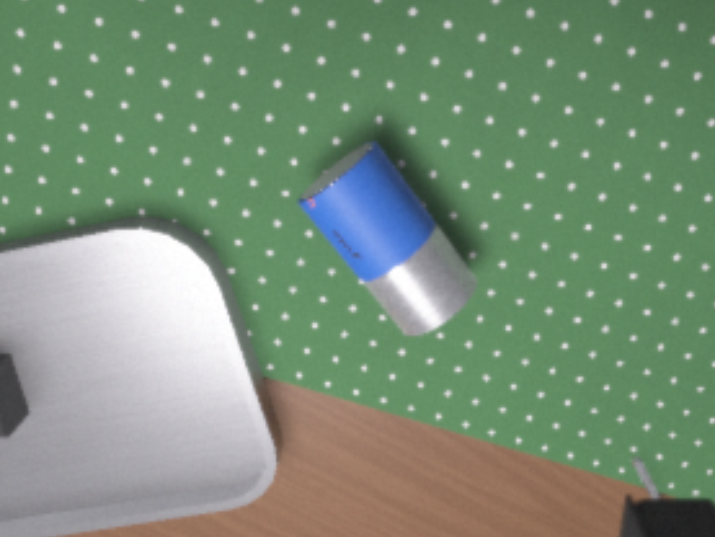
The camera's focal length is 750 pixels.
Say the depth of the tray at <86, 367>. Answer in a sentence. The camera is 12 inches from the tray at <86, 367>.
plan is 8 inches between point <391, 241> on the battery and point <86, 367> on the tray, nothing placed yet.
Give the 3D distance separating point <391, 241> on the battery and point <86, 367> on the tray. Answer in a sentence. They're about 6 inches apart.
